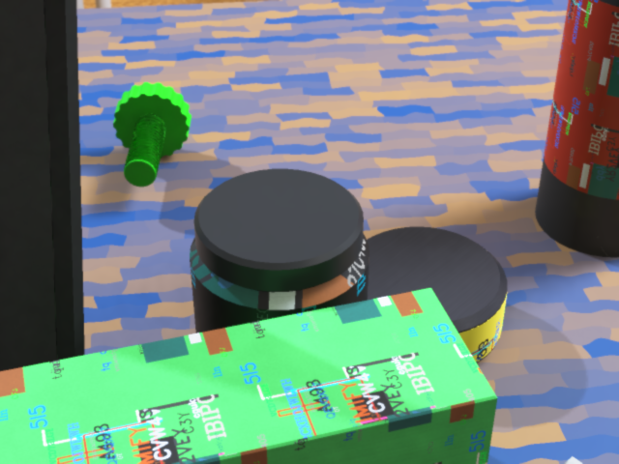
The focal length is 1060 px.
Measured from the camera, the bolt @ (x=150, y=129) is 65 cm away.
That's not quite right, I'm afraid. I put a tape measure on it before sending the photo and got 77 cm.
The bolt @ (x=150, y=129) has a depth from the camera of 77 cm.
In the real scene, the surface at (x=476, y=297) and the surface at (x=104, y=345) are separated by 23 cm, point to point.
